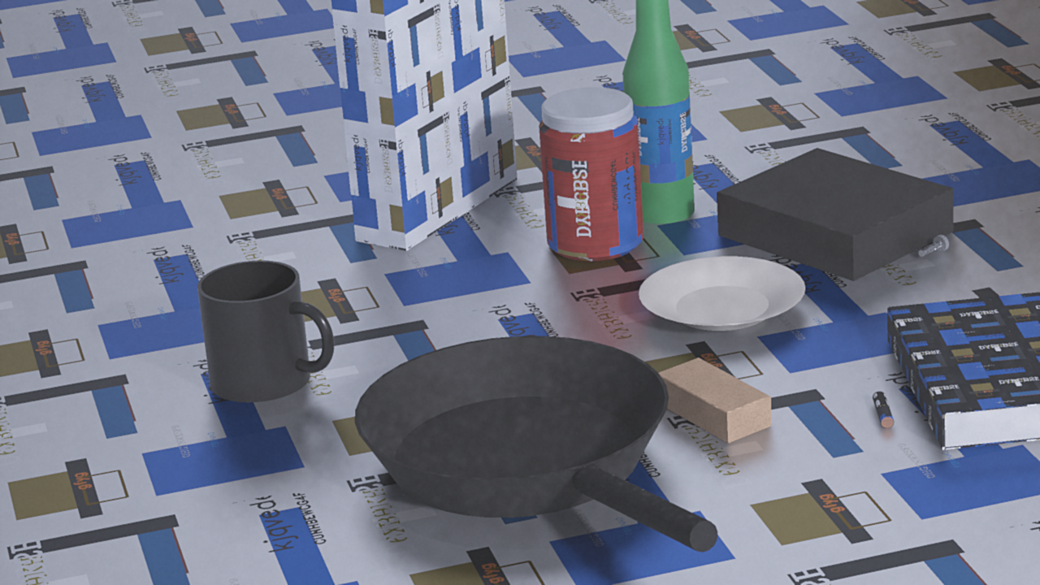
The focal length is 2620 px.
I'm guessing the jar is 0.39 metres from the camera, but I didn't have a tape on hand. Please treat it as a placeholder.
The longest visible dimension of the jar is 0.15 metres.
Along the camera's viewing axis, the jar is 2.3 metres out.
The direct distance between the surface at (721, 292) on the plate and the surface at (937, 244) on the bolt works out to 0.2 metres.
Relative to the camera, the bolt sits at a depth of 2.3 metres.
